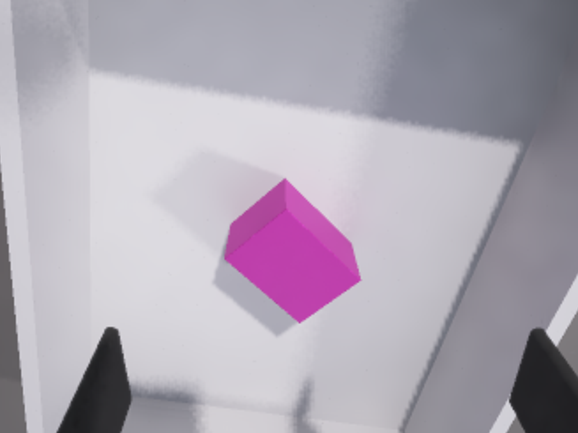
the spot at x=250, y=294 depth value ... 249 mm.
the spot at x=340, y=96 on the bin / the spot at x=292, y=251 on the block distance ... 69 mm.
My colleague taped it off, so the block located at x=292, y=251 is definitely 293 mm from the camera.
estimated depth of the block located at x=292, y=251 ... 293 mm.
